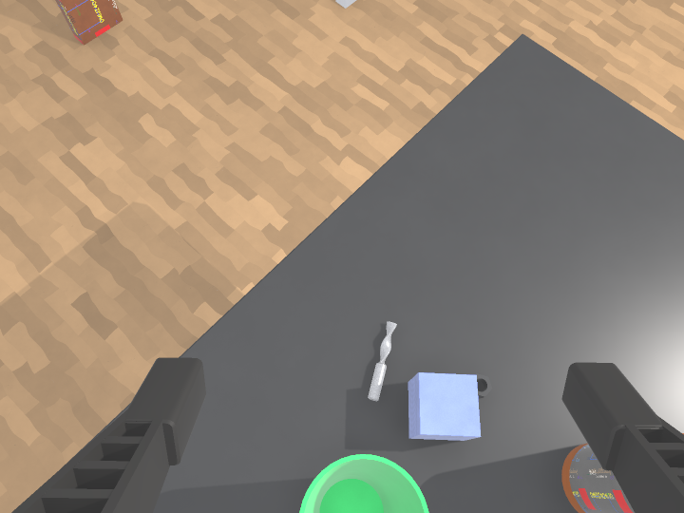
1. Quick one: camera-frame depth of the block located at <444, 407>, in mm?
432
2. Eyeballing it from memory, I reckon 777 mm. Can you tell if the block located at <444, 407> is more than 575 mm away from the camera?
no
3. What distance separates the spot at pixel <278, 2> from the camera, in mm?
1727
